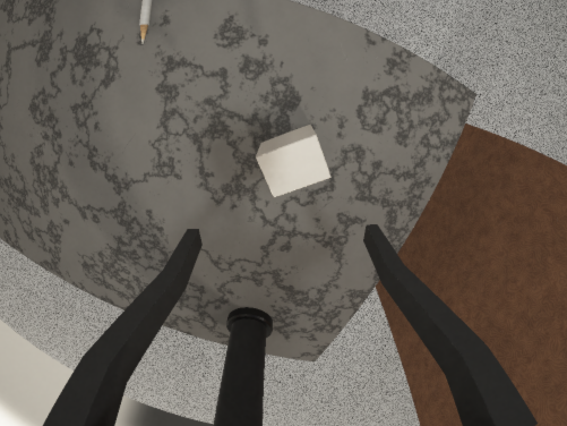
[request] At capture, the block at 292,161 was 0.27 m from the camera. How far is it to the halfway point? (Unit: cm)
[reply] That comes to 13.5 centimetres.
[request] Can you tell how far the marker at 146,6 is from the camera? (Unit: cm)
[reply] The camera is 22.4 centimetres from the marker at 146,6.
